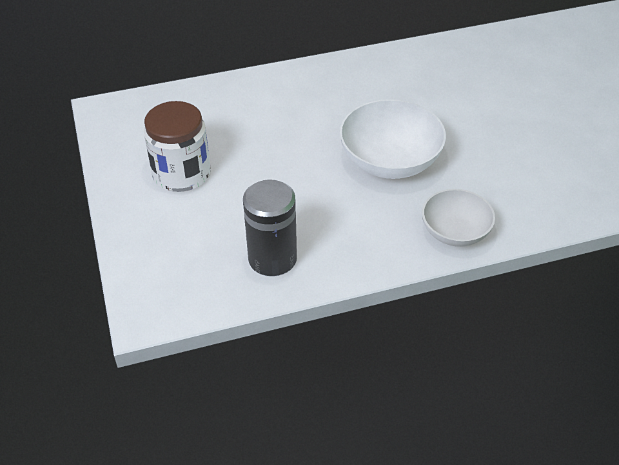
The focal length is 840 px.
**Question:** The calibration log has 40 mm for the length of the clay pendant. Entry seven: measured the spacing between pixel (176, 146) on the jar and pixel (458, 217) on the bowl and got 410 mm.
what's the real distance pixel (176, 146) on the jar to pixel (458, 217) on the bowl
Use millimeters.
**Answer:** 410 mm

